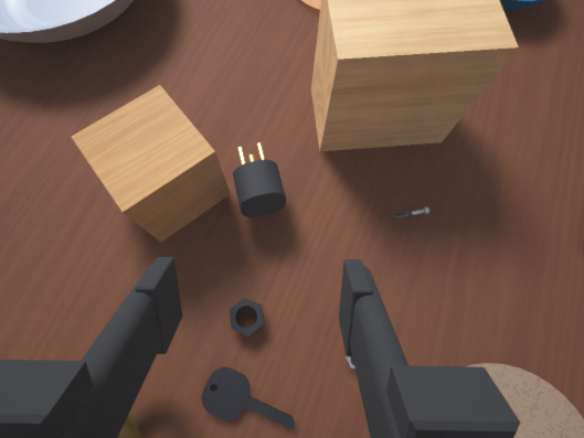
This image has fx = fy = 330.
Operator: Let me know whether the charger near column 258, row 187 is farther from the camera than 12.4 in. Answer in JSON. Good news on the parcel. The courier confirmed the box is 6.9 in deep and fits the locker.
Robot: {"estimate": false}
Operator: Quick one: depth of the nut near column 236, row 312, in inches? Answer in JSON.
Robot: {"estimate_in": 7.8}
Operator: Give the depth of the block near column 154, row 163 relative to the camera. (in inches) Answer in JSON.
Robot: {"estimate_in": 7}
